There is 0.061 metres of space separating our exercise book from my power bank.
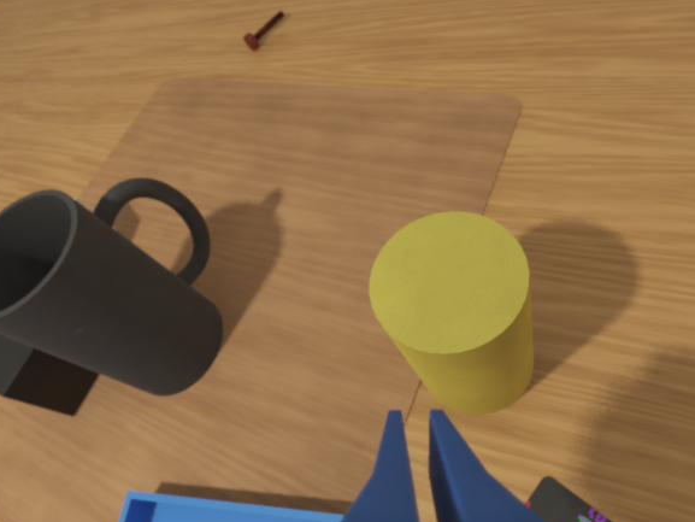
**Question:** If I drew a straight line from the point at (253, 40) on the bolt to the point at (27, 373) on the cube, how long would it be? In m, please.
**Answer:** A string stretched from the point at (253, 40) on the bolt to the point at (27, 373) on the cube would measure 0.308 metres.

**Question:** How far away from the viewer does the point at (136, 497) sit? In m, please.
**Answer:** The point at (136, 497) has a depth from the camera of 0.239 metres.

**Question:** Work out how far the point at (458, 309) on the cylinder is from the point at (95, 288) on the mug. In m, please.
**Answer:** The 3D distance between the point at (458, 309) on the cylinder and the point at (95, 288) on the mug comes to 0.153 metres.

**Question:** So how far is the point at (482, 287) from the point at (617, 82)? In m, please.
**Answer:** Taking depth into account, the point at (482, 287) and the point at (617, 82) are 0.206 metres apart.

